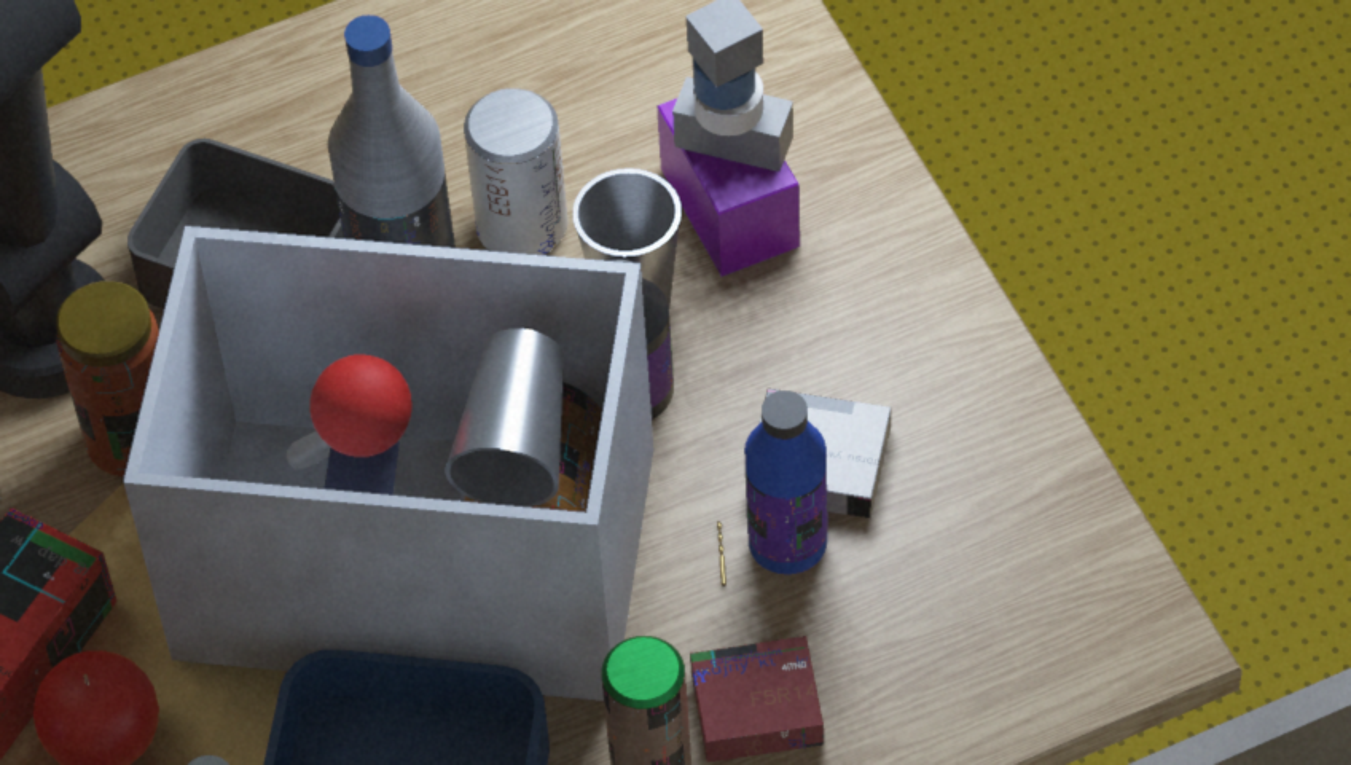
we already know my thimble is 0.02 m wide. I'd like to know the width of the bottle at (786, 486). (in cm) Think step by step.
Distance from the camera ≈ 270.5 cm
Opposite edges: (746, 482), (826, 481)
Span in the image = √((826 − 746)² + (482 − 481)²) = 80 px
Focal length ≈ 4120 px
Actual span = distance from the camera × span in the image / focal length = 270.5 × 80 / 4120 = 5.3 cm
